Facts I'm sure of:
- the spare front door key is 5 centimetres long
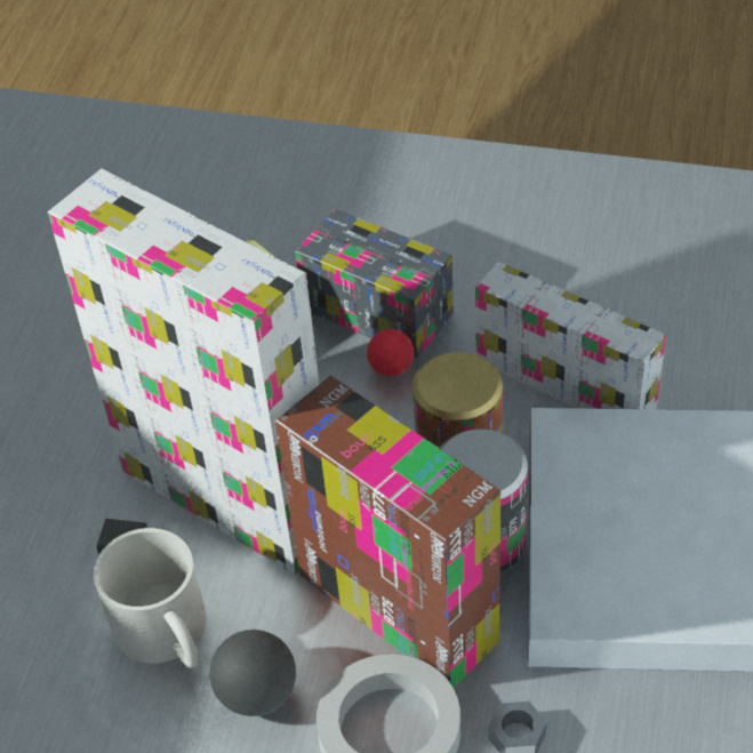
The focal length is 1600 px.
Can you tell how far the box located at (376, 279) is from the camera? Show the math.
Actual size ≈ 15.4 cm
Edges: (299, 249), (451, 313)
Apparent size = sqrt((451 - 299)^2 + (313 - 249)^2) = 165 px
Distance from the camera = focal length * actual size / apparent size = 1600 * 15.4 / 165 = 149.3 cm
